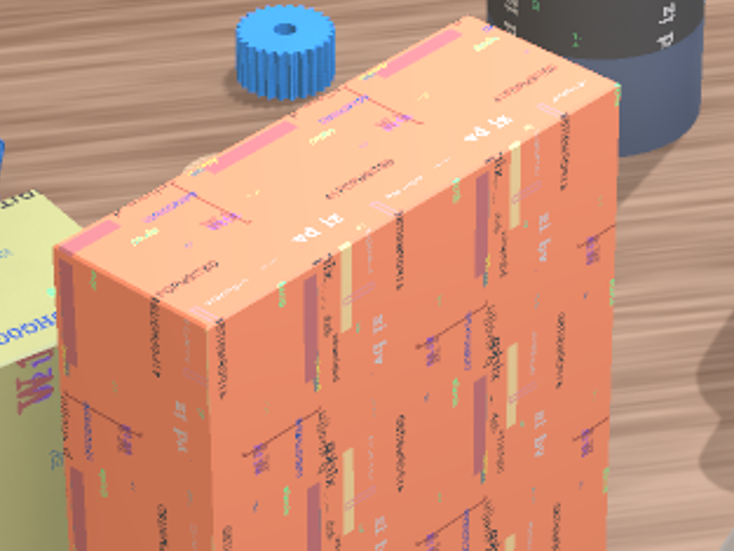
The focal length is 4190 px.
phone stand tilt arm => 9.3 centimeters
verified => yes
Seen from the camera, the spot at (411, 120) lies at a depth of 109.3 centimeters.
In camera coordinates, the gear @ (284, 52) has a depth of 147.3 centimeters.
